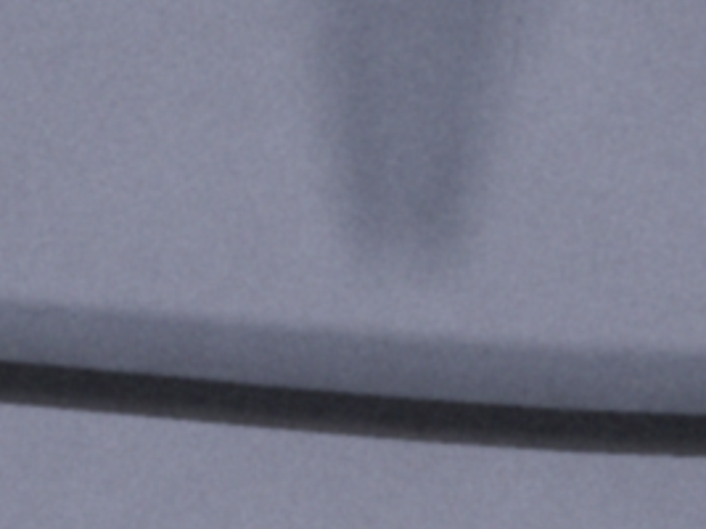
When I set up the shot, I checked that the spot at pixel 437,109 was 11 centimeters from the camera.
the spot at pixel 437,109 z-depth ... 11 centimeters
